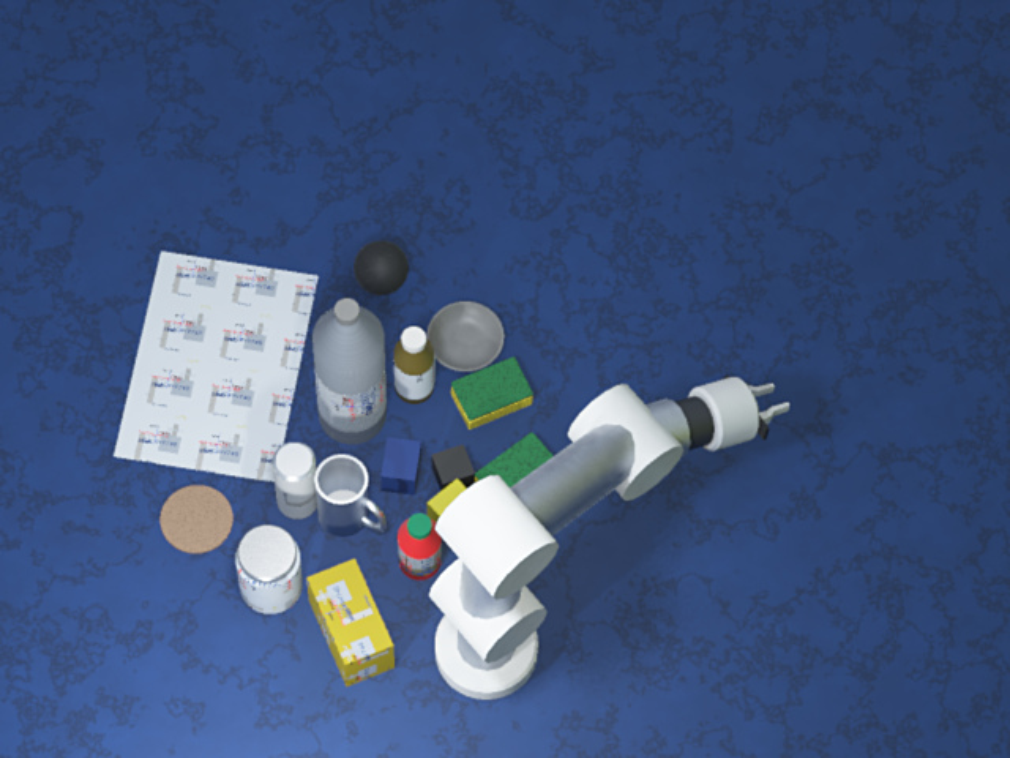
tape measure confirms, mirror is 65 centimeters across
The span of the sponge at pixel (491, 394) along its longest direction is 9 centimeters.
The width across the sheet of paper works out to 21 centimeters.
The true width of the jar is 8 centimeters.
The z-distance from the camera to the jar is 417 centimeters.
